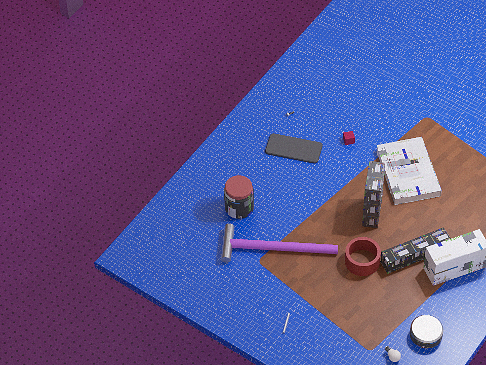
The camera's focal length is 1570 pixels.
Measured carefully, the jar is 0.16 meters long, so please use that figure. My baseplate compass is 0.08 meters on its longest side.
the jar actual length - 0.16 meters
